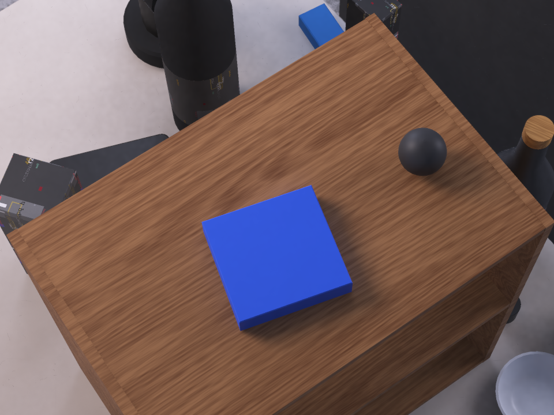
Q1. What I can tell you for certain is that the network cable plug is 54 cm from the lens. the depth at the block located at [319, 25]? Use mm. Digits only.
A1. 1585

